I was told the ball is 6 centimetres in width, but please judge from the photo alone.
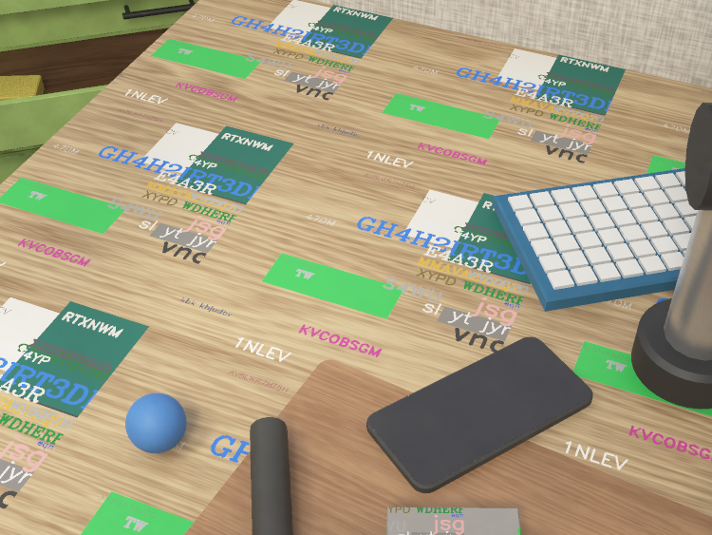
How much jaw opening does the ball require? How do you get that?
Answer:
Distance ≈ 68.1 cm
Endpoints: (125, 423), (186, 423)
Span in the image = 186 − 125 = 61 px
Focal length ≈ 1050 px
Physical span = distance × span in the image ÷ focal length = 68.1 × 61 ÷ 1050 = 4.0 cm
